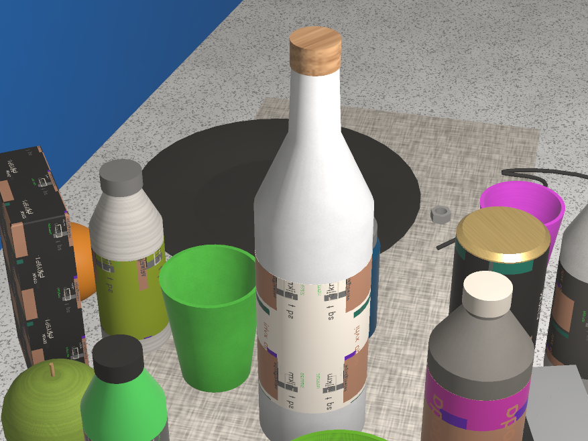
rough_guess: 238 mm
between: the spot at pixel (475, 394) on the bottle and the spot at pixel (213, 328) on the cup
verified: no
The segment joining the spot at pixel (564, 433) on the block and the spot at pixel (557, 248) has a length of 259 mm.
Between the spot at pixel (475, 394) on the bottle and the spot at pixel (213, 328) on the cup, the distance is 199 mm.
